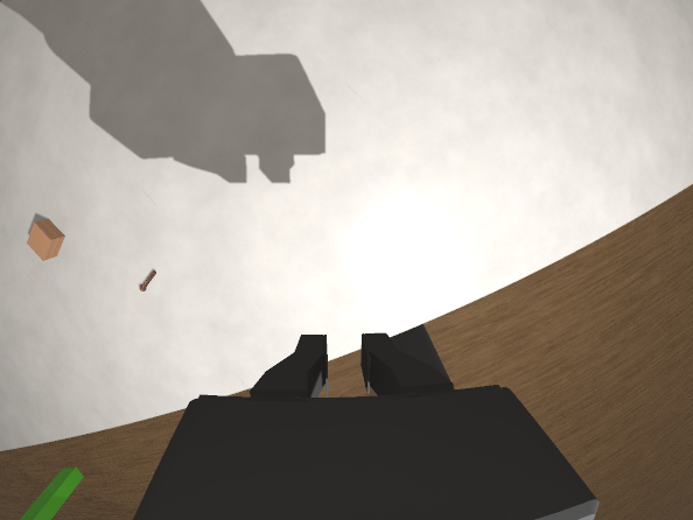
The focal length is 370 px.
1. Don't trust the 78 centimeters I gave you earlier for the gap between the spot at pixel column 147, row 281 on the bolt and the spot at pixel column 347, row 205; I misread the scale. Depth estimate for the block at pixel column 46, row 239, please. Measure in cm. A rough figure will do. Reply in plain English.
About 33 centimeters from the camera.
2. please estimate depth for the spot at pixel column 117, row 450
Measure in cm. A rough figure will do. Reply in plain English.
138 centimeters, roughly.
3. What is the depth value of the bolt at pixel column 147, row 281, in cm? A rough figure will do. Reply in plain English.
Approximately 36 centimeters.
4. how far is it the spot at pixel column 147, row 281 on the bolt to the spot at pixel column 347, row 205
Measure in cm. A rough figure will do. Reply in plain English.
It comes to 23 centimeters.
